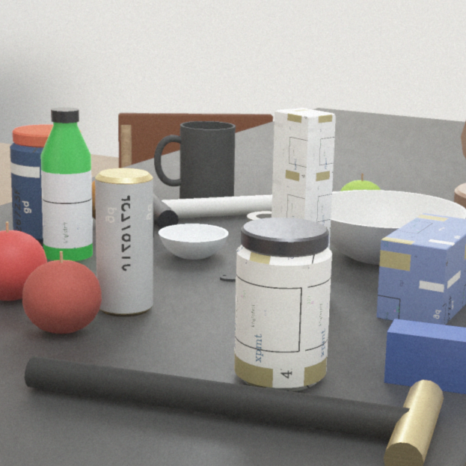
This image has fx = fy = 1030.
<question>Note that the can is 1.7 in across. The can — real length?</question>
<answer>4.5 in</answer>
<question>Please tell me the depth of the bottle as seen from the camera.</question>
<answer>36.2 in</answer>
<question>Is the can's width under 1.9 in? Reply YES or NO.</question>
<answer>YES</answer>
